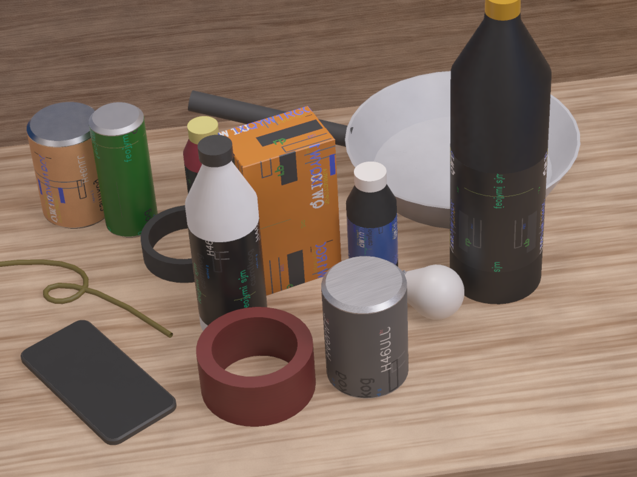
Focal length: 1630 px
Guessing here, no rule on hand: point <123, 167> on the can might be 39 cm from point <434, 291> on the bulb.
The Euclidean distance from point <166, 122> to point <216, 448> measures 152 cm.
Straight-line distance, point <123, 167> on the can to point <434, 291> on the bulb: 33 cm.
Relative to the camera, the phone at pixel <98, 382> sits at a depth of 147 cm.
